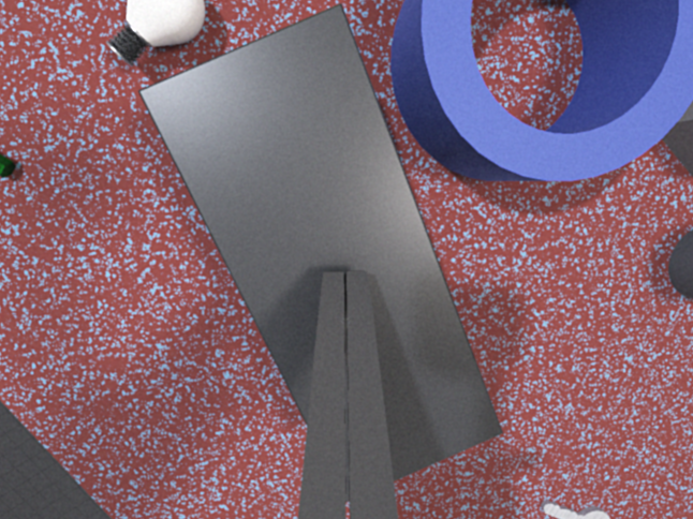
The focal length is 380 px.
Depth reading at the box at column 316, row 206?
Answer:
12.7 cm
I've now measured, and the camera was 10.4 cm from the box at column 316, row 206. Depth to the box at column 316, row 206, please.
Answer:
10.4 cm
